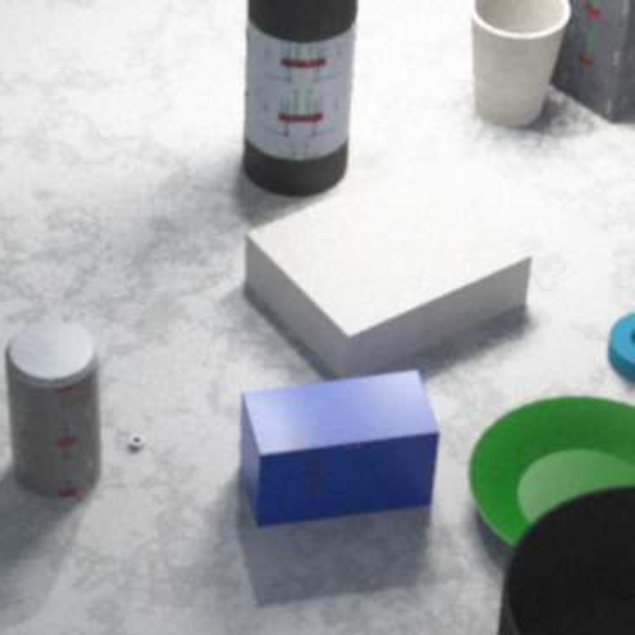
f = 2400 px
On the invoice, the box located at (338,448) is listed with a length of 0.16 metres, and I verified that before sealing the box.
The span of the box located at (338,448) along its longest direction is 0.16 metres.
